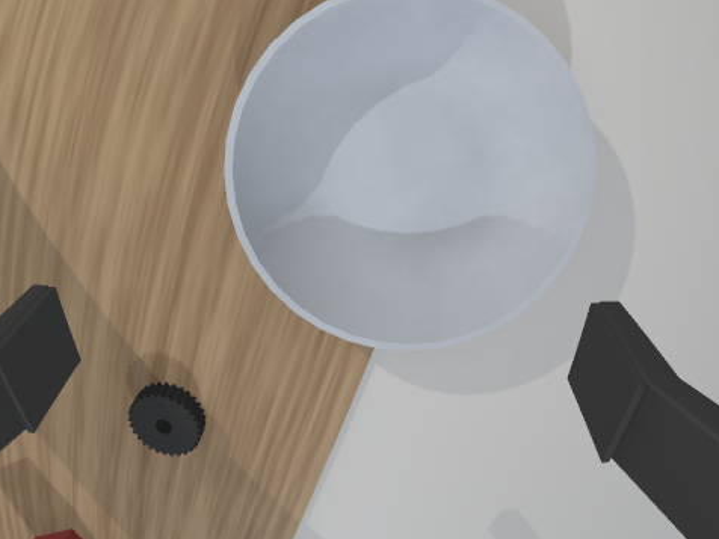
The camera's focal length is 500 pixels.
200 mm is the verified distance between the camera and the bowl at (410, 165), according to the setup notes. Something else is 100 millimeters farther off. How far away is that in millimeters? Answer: 300 millimeters
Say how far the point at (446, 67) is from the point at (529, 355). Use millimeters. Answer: approx. 145 millimeters
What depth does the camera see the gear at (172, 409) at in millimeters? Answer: approx. 227 millimeters
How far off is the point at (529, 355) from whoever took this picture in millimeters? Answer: approx. 239 millimeters
